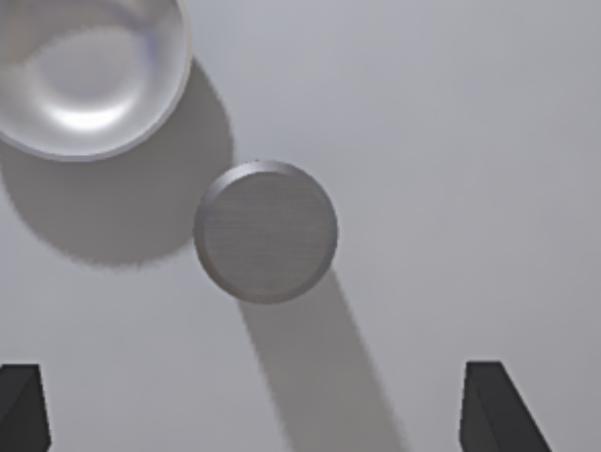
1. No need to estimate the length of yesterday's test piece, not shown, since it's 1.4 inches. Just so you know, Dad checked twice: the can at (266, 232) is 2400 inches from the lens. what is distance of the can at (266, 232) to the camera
2400 inches can't be right. It looks like about 10.6 inches.
